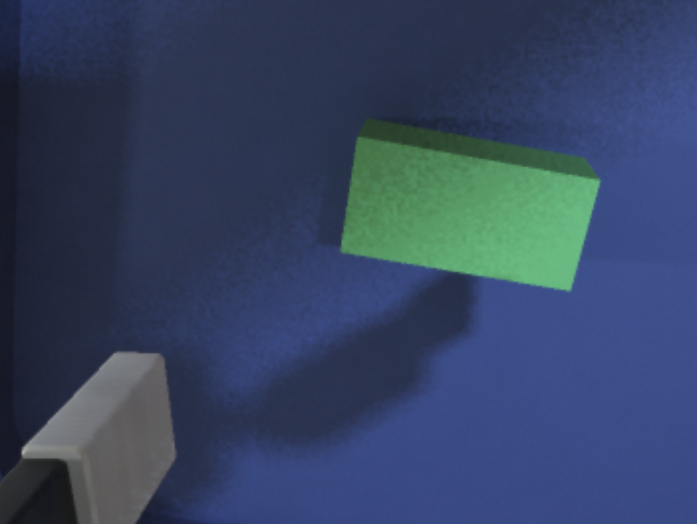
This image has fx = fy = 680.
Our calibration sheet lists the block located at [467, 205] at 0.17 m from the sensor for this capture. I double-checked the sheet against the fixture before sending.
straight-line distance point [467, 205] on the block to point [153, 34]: 0.09 m
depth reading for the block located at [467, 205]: 0.17 m
